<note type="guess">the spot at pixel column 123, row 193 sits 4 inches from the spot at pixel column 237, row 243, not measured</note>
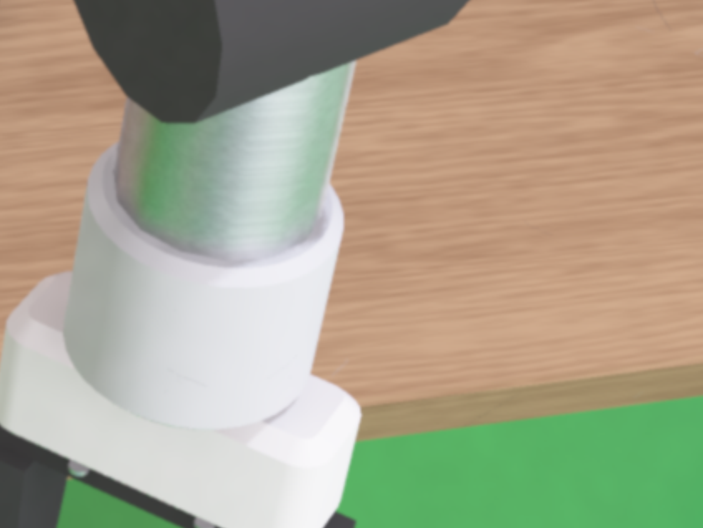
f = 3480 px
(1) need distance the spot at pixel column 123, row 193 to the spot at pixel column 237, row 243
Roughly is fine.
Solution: 1 inch.
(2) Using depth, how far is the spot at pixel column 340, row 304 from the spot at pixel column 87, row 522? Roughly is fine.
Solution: 36 inches.
